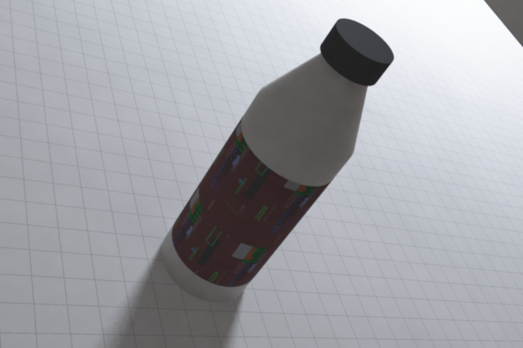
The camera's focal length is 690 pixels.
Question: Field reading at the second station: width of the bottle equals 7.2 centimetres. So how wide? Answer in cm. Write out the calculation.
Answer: True size = 7.2 cm (as stated)
Answer: 7.2 cm
